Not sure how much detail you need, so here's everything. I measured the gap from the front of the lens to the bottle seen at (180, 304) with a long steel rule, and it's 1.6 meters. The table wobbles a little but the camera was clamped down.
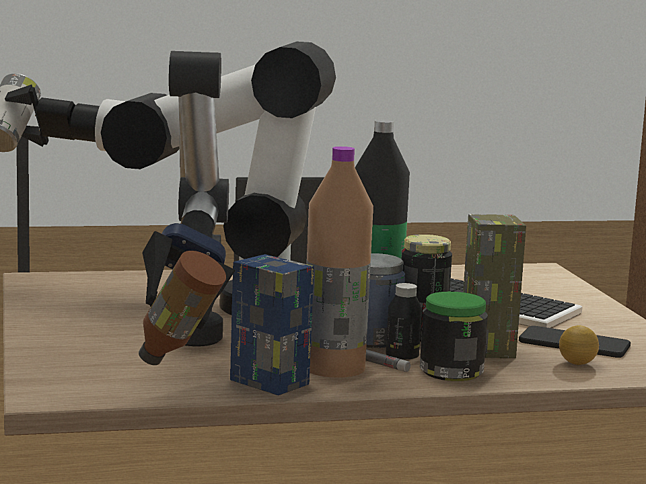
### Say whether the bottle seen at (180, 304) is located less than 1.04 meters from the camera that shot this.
no

